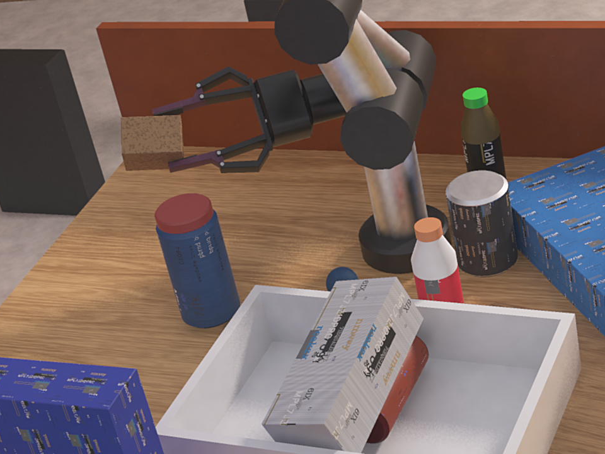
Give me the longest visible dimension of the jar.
~0.16 m

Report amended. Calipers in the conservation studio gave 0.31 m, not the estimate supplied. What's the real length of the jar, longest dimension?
0.31 m

